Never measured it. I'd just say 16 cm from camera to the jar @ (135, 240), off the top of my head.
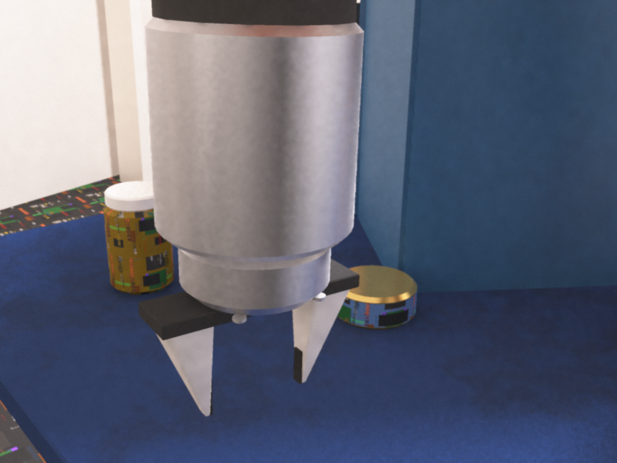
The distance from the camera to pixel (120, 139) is 377.9 cm.
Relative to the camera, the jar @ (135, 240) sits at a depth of 71.1 cm.
